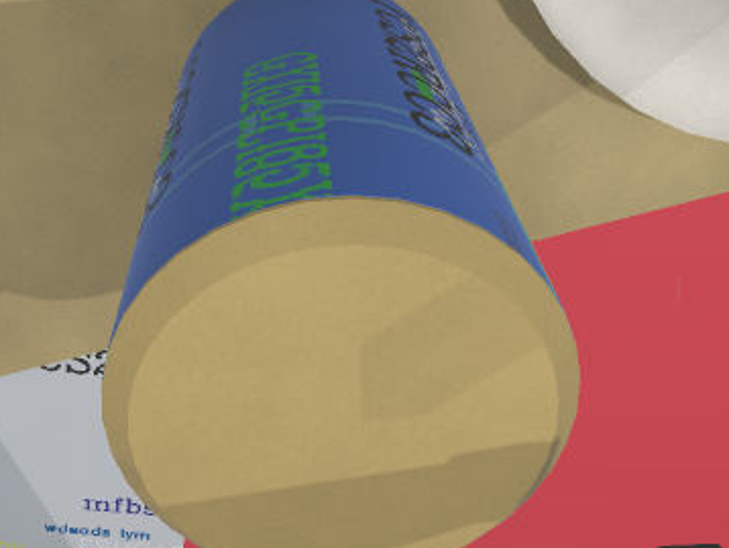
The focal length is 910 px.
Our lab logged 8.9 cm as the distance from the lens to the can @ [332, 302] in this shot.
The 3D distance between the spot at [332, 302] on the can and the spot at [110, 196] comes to 11.1 cm.
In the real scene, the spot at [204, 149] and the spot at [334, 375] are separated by 3.4 cm, point to point.
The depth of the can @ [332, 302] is 8.9 cm.
